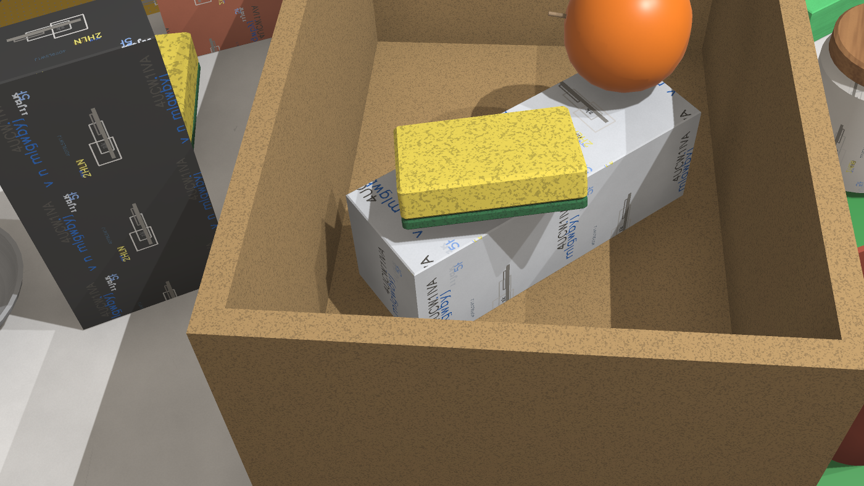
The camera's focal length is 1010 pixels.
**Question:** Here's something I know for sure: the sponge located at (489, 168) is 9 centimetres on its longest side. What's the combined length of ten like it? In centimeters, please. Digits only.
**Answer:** 90

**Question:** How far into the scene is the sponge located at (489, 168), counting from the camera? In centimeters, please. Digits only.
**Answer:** 48.4

